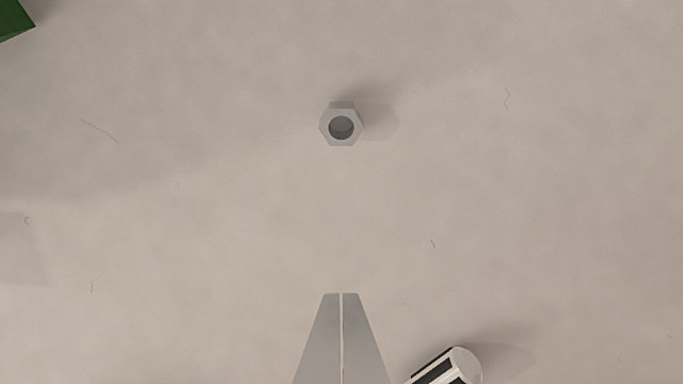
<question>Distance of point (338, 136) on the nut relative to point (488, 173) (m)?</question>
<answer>Approx. 0.056 m</answer>
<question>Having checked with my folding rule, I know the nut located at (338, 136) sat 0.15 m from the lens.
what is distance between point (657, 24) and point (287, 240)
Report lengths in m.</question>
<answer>Approx. 0.149 m</answer>
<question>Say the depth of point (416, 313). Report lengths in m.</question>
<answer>Approx. 0.2 m</answer>
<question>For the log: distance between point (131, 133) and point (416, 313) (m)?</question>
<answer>Approx. 0.143 m</answer>
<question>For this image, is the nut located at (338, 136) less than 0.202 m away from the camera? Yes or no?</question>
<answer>Yes</answer>
